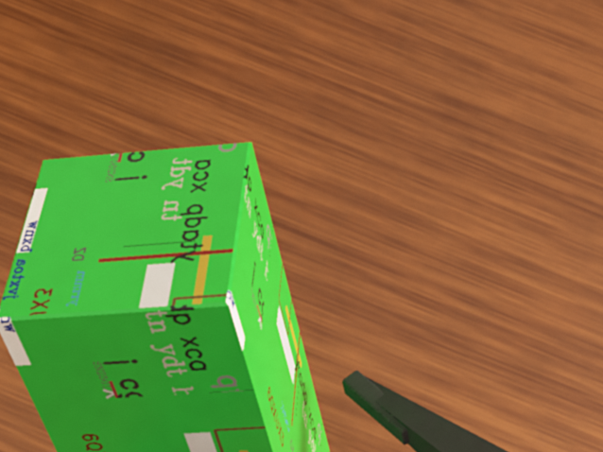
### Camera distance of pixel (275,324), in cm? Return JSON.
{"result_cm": 44}

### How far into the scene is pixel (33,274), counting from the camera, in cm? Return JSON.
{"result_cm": 40}

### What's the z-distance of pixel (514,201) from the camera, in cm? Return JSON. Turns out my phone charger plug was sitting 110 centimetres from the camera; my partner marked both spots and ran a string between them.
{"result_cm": 70}

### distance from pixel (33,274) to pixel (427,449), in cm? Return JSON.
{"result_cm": 14}

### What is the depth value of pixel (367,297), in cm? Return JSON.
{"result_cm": 68}

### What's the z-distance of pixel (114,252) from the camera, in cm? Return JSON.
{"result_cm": 40}

